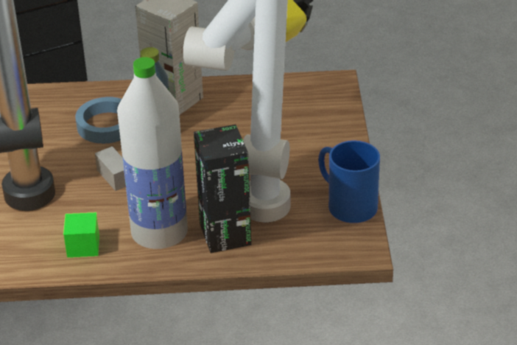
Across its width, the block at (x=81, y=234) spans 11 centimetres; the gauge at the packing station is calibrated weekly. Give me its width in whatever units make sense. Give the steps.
Real size ~ 11.0 cm (your figure)
Answer: 11.0 cm
